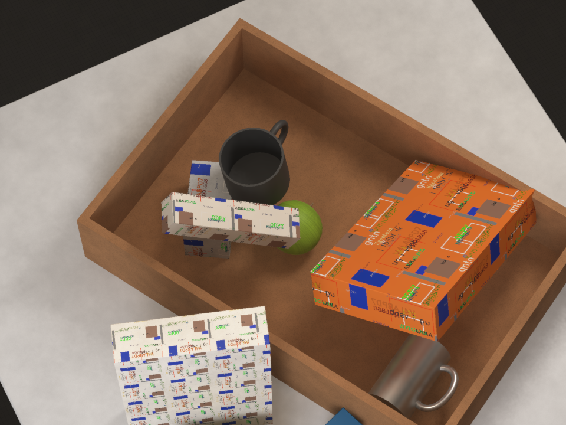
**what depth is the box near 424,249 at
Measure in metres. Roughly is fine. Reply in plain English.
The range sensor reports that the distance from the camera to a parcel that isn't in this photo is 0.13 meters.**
Depth: 2.6 meters.

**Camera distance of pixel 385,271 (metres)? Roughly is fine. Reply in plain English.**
It's roughly 2.6 meters from the lens.

